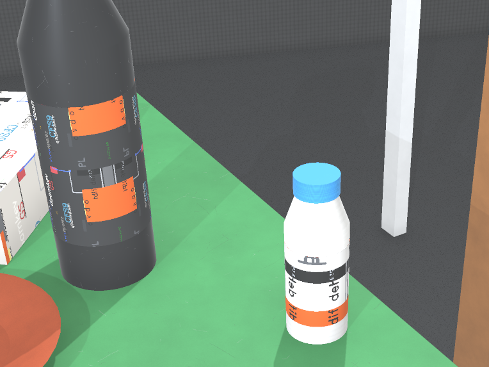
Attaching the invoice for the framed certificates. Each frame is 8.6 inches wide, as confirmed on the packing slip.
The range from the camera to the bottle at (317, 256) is 21.7 inches.
